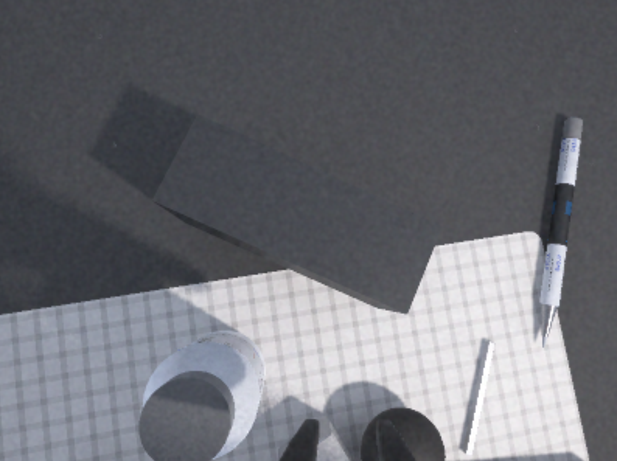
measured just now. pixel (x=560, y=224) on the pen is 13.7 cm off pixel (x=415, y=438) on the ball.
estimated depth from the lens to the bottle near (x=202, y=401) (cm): 13.8
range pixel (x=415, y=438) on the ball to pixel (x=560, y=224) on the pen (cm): 13.7
